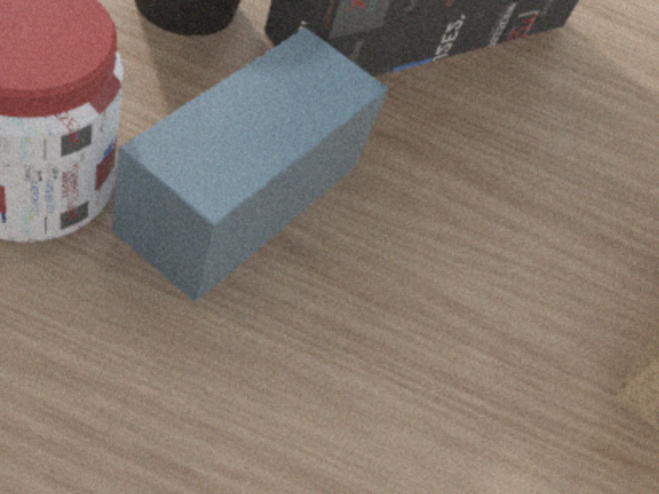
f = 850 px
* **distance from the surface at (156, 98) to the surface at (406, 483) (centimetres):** 24
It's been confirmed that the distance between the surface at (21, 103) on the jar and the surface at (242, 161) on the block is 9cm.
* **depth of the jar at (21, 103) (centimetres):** 30
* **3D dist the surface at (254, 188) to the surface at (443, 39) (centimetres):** 21
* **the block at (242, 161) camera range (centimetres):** 35
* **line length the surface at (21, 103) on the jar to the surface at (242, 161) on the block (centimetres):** 9
